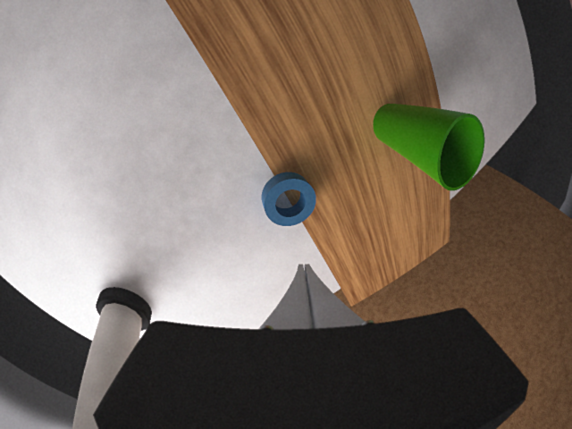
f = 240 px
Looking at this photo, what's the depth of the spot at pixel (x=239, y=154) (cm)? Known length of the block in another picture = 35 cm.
Roughly 22.3 cm.
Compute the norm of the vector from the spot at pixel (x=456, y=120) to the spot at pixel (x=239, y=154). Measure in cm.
Roughly 19.2 cm.
